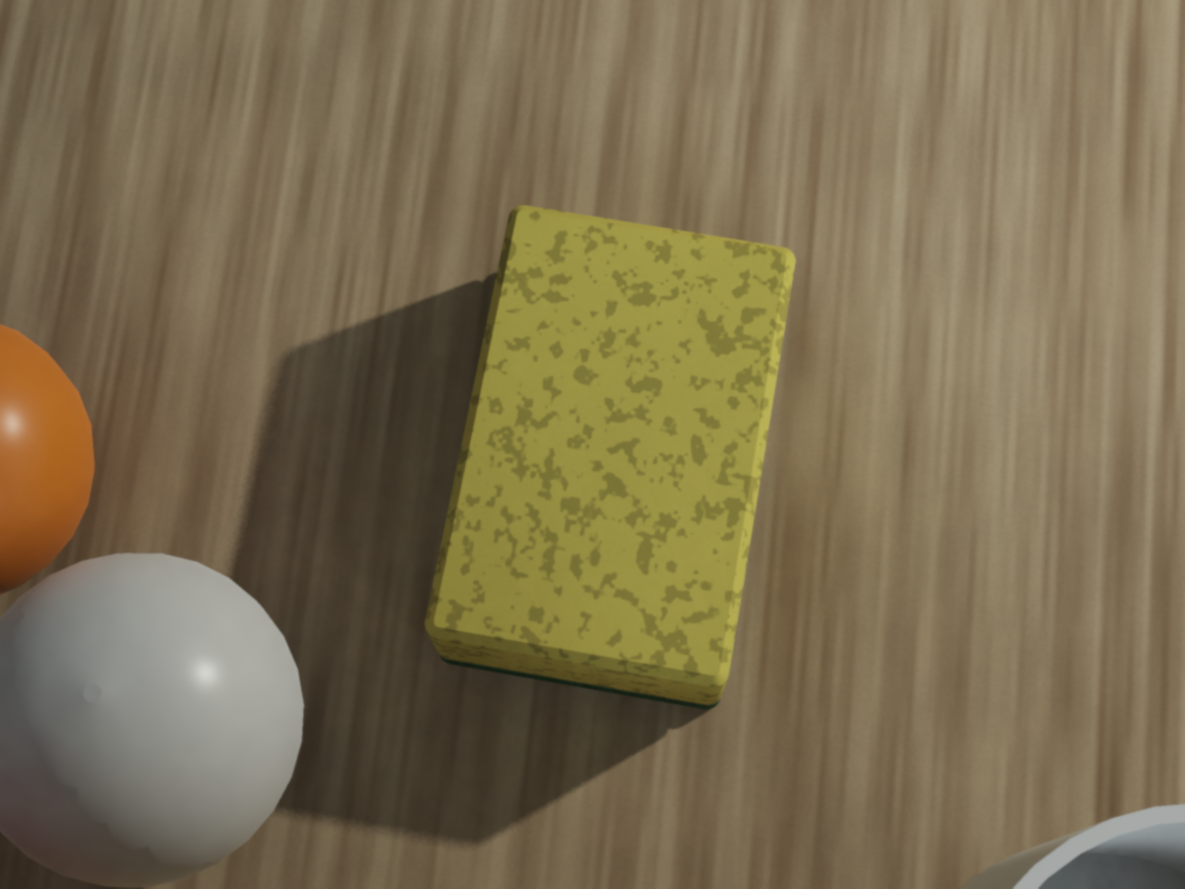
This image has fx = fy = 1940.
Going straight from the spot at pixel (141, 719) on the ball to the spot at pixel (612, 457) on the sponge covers 10.9cm.
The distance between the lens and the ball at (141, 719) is 35.9cm.
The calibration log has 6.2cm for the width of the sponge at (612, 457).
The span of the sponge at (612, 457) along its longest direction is 9.9cm.
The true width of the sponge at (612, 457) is 6.2cm.
